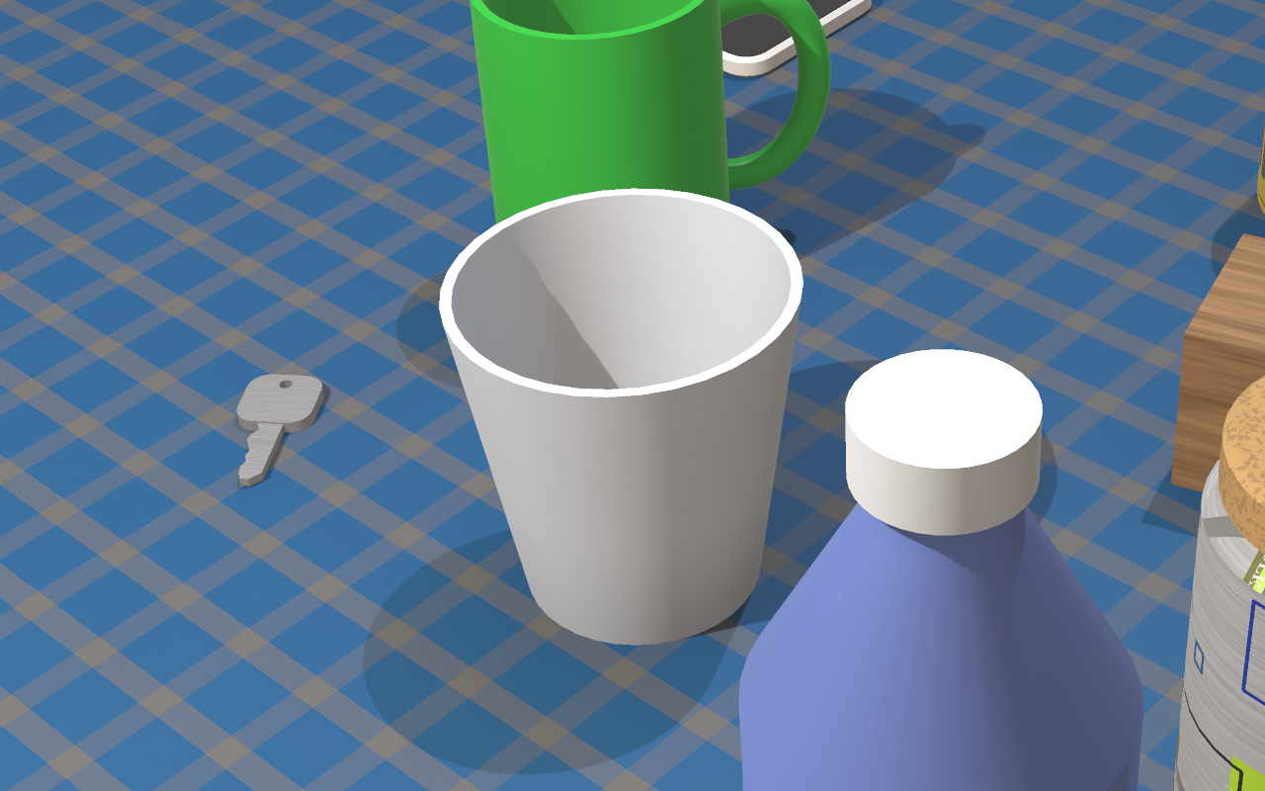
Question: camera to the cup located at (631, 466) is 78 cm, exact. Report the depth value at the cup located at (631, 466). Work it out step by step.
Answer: Depth = 78.0 cm (your figure)
No estimate is needed, so the answer is 78.0 cm.
